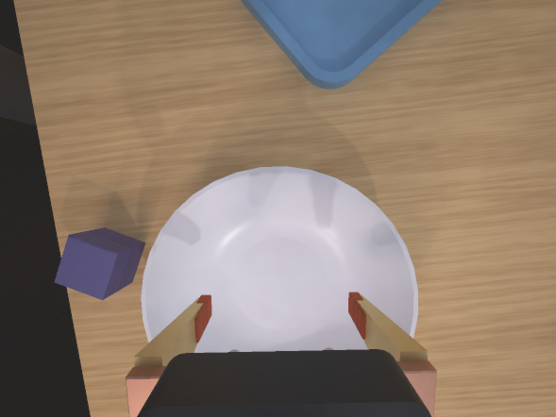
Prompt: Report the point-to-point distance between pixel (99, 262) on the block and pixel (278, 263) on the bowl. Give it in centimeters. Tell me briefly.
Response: Around 13.1 cm.

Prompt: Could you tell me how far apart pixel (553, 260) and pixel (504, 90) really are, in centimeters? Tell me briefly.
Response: Somewhere around 14.6 cm.

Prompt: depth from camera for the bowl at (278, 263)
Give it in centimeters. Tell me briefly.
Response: Depth: 20.8 cm.

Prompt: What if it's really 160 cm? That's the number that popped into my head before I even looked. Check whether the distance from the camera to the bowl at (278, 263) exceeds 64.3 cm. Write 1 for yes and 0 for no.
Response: 0

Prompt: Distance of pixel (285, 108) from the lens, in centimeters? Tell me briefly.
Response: 20.3 cm or so.

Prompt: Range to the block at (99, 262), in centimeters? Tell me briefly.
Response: Roughly 17.9 cm from the viewpoint.

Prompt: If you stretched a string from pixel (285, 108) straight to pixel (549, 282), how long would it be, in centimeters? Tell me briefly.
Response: About 26.4 cm, straight-line.

